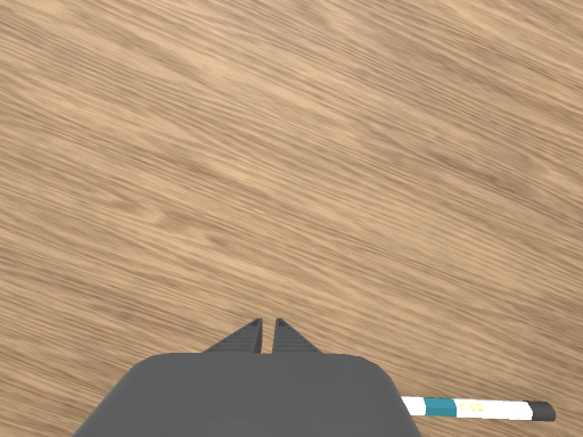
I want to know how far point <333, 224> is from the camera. 172 mm
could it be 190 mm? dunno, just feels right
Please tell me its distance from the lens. 172 mm
